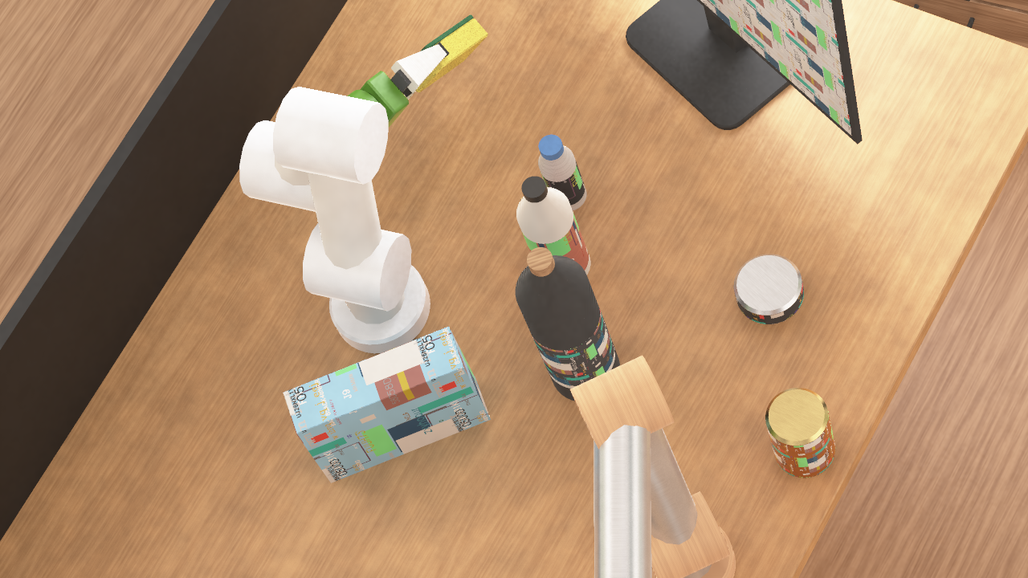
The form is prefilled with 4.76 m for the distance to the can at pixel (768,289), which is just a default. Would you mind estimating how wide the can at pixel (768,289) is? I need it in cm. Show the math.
Distance from the camera: about 308.1 cm
Edge pixels: (734, 289), (803, 289)
Span in the image = 803 - 734 = 69 px
Focal length: about 2490 px
Real span = distance from the camera * span in the image / focal length = 308.1 * 69 / 2490 = 8.5 cm
